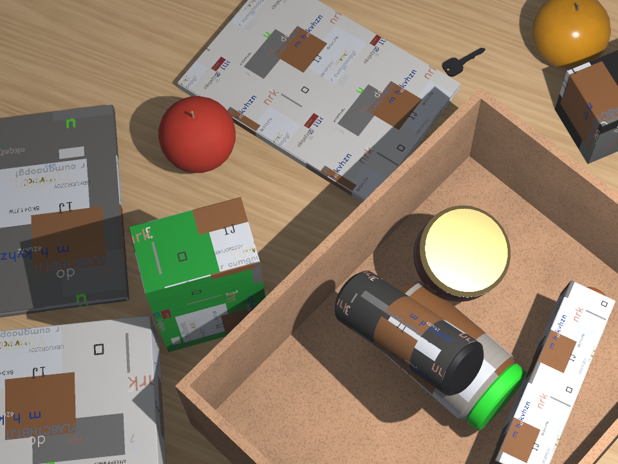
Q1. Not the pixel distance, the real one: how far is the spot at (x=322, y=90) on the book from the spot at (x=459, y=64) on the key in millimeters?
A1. Straight line: 150 mm.

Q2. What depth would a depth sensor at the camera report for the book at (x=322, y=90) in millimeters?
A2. The depth is 1312 mm.

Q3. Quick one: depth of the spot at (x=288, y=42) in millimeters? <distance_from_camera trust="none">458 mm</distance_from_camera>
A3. About 1337 mm.

